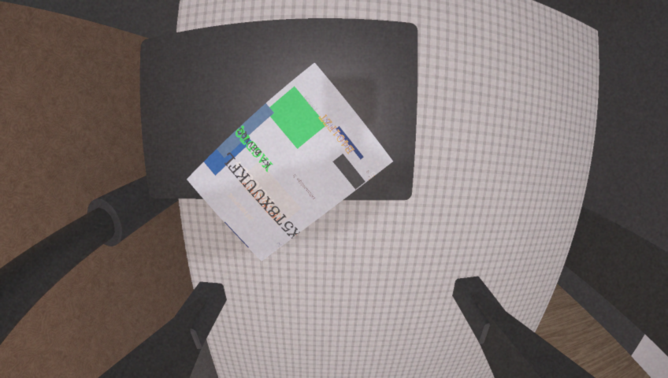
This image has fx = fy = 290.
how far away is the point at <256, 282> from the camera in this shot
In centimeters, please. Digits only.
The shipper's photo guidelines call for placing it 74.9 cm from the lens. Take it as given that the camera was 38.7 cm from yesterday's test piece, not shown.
44.5
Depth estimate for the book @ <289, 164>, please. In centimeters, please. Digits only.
35.6
